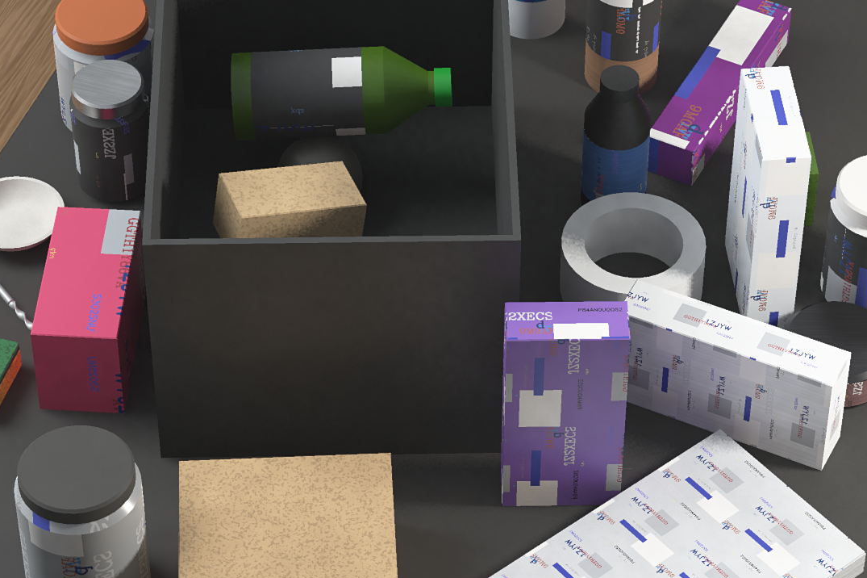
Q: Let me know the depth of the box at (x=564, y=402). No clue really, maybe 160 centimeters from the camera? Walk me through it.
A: Actual span: about 8.6 cm
Endpoints: (503, 402), (625, 405)
Apparent span = sqrt((625 - 503)^2 + (405 - 402)^2) = 122 px
Focal length: about 3290 px
Depth = focal length * actual span / apparent span = 3290 * 8.6 / 122 = 231.9 cm
